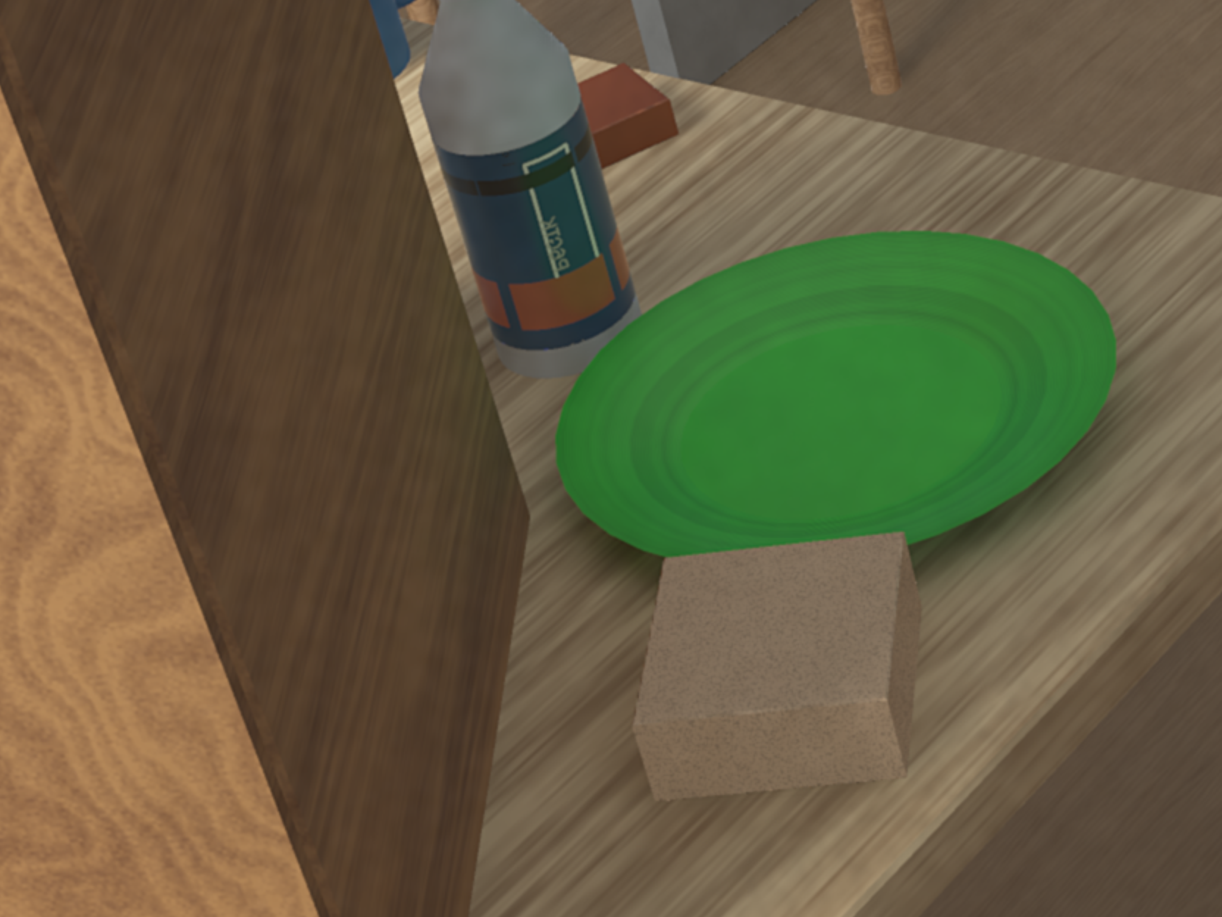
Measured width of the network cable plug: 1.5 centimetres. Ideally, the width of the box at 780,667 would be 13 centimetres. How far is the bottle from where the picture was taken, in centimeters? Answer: About 142 centimetres
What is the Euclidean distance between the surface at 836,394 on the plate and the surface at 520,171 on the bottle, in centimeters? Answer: About 16 centimetres
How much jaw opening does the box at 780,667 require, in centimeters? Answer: About 10 centimetres
